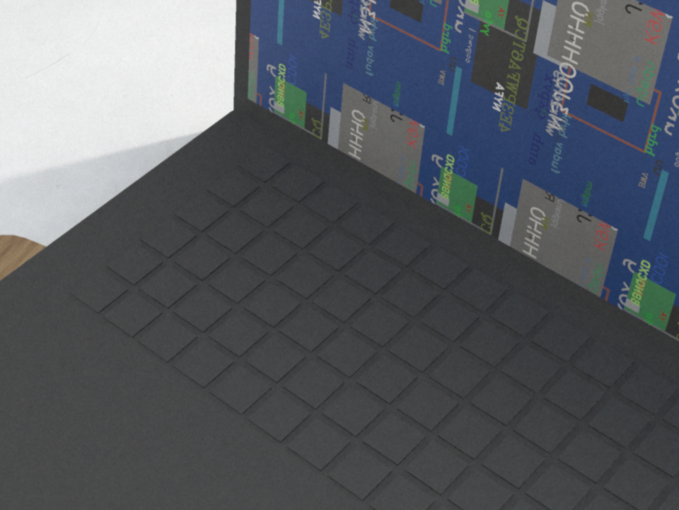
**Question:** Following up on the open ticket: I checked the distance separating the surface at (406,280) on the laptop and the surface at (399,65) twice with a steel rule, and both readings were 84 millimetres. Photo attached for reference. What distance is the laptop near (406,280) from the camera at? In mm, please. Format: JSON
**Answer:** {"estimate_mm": 551}

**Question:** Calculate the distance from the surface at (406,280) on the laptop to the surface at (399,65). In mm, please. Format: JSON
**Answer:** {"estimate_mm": 84}

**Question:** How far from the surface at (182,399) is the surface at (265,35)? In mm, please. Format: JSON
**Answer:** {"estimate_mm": 166}

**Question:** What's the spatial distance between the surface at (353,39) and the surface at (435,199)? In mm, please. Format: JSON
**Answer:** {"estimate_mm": 72}

